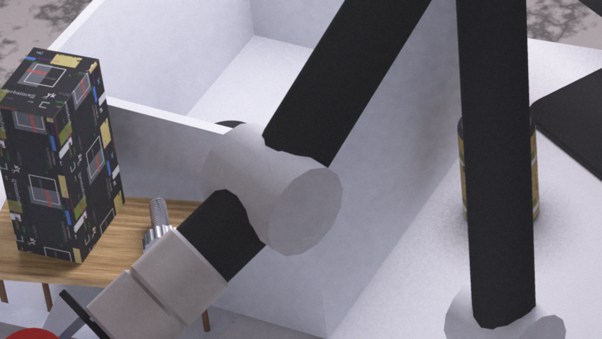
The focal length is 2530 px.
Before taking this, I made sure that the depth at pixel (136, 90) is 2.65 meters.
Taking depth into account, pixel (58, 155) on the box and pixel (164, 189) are 0.2 meters apart.
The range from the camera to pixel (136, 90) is 2.65 meters.
